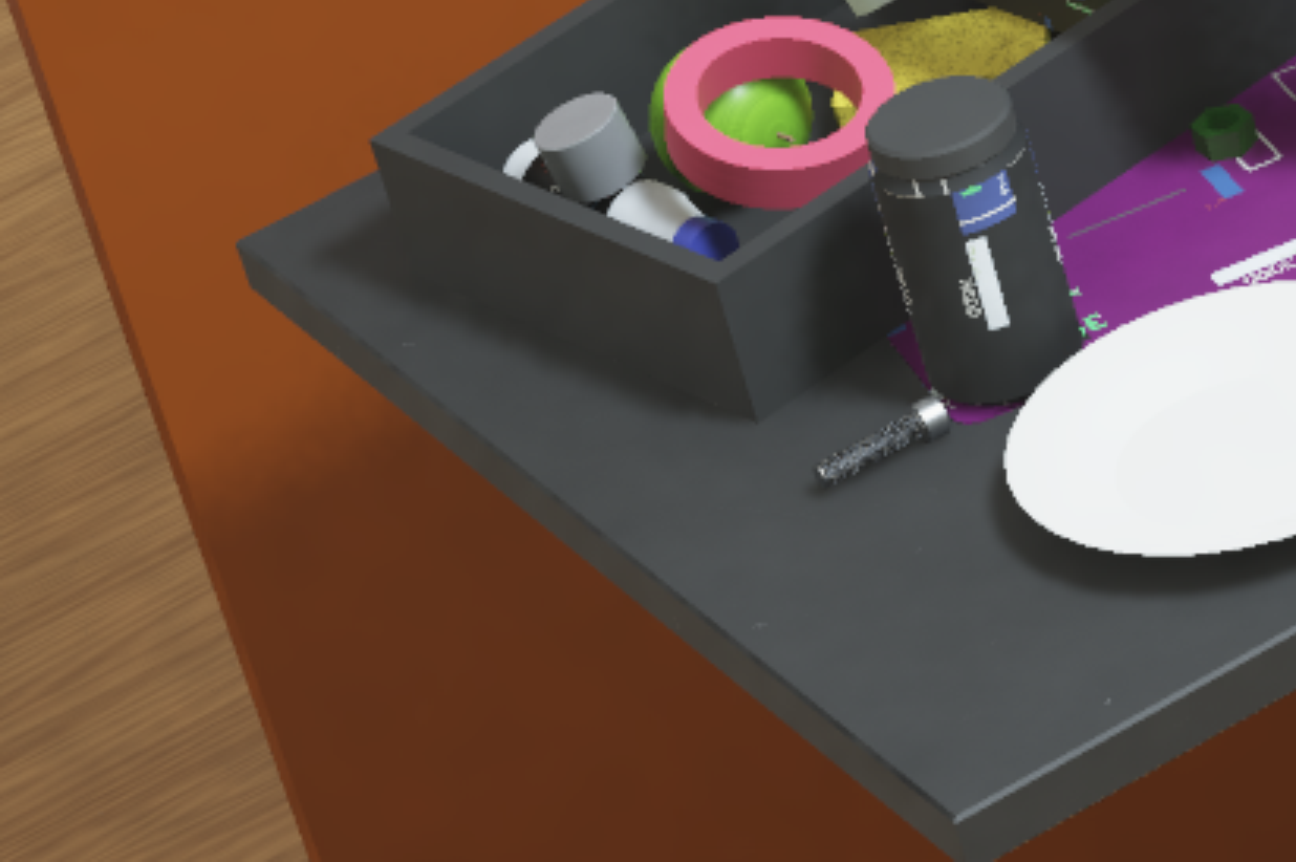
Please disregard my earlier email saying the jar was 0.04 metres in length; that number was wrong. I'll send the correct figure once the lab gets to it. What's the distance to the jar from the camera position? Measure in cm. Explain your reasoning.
Real size ≈ 14.7 cm
Opposite edges: (927, 80), (1016, 402)
Apparent size = √((1016 - 927)² + (402 - 80)²) = 334 px
Focal length ≈ 7360 px
Distance from the camera = focal length · real size / apparent size = 7360 · 14.7 / 334 = 323.9 cm
